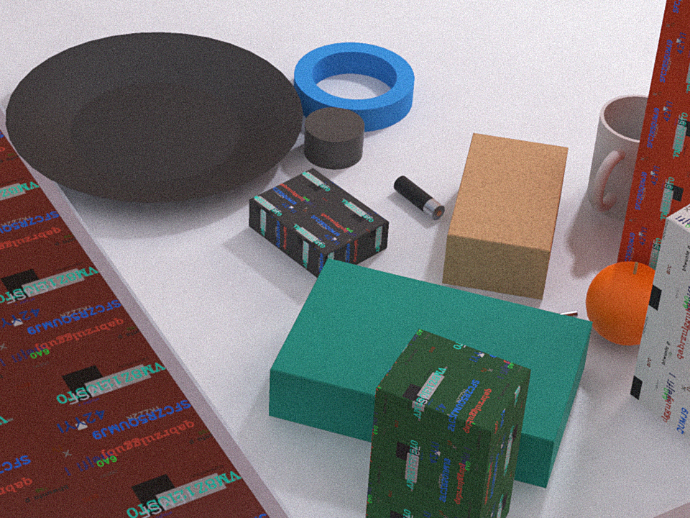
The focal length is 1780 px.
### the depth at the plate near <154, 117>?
Its depth is about 1.55 m.

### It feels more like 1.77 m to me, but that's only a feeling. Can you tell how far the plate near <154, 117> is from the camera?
The plate near <154, 117> sits about 1.55 m away.

